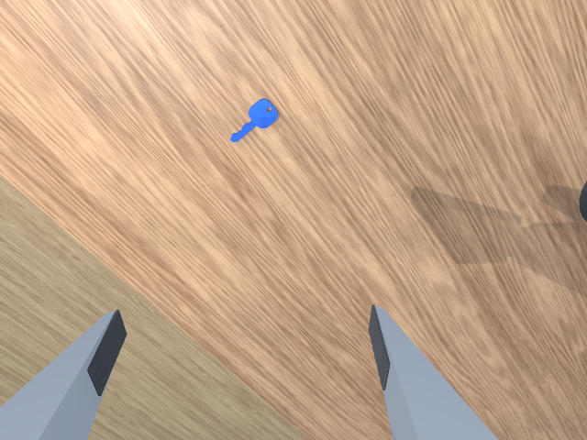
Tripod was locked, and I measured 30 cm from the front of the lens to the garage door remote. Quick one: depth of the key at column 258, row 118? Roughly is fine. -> 35 cm
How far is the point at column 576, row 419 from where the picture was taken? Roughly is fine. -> 56 cm
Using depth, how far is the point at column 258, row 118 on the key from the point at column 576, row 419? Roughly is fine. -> 60 cm
